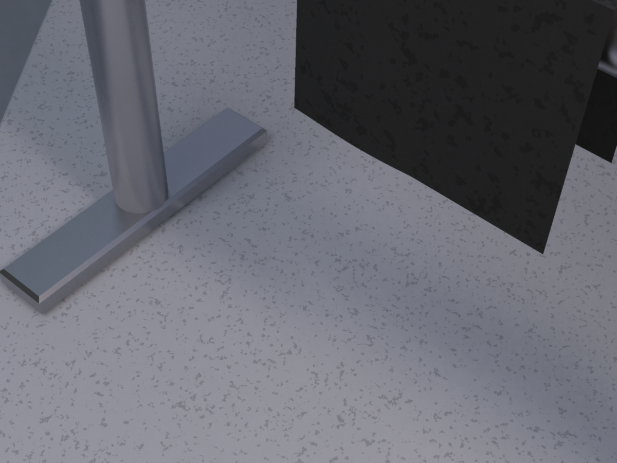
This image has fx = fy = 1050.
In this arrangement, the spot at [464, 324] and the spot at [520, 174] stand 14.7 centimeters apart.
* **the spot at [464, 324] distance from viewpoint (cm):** 38.4
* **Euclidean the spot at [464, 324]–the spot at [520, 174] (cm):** 14.7
